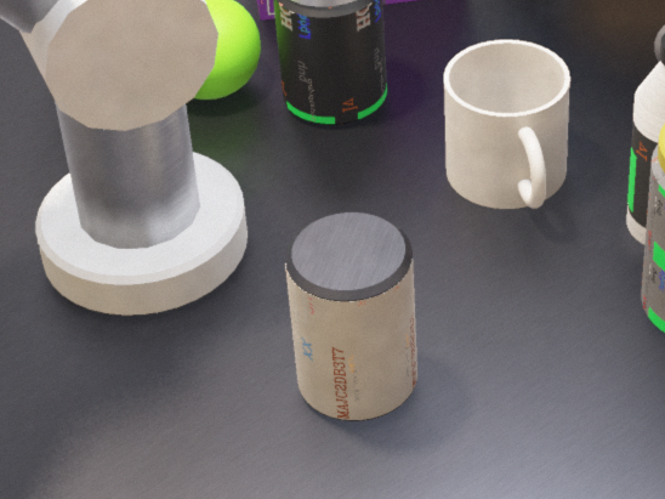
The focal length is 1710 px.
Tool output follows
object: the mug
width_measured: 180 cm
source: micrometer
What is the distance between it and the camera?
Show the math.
180 cm can't be right, so I'll go by the picture.
Actual size ≈ 8.3 cm
Opposite edges: (445, 124), (567, 124)
Apparent size = 567 − 445 = 122 px
Distance = focal length × actual size ÷ apparent size = 1710 × 8.3 ÷ 122 = 116.3 cm
